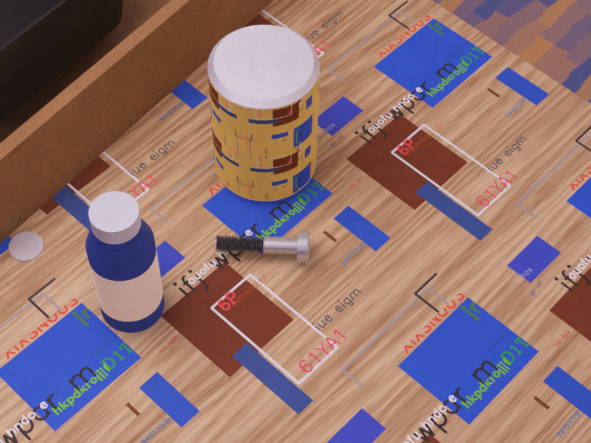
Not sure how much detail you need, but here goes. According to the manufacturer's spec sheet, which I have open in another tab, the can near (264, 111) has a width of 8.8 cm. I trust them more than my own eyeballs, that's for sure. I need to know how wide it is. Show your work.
Real size ~ 8.8 cm (your figure)
Answer: 8.8 cm
